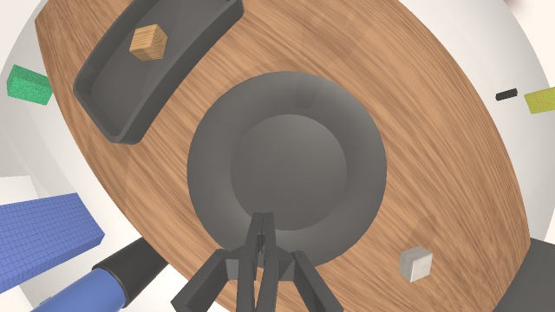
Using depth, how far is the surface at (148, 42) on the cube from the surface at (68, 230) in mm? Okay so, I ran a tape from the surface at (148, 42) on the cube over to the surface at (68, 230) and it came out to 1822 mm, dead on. 1822 mm
